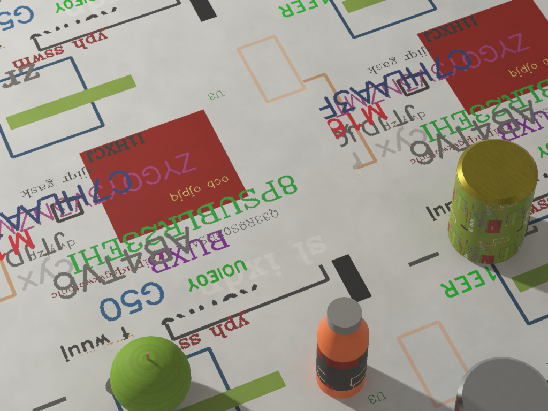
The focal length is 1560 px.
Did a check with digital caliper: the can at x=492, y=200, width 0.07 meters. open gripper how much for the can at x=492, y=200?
0.07 meters
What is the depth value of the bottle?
1.3 meters
